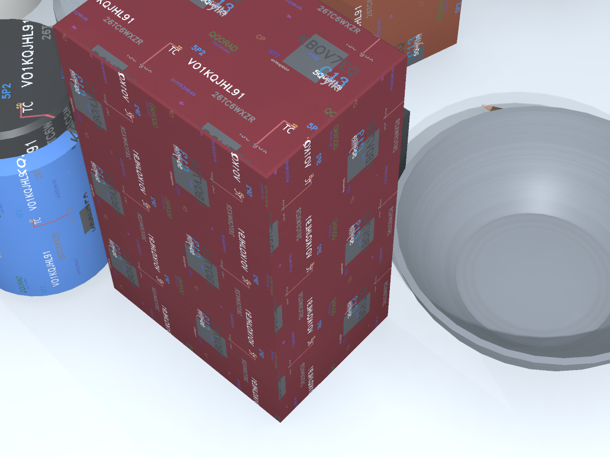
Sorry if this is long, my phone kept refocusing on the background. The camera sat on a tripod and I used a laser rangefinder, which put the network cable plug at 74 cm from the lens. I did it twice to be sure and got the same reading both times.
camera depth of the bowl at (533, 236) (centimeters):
58.3
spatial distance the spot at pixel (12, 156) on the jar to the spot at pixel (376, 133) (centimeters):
14.3
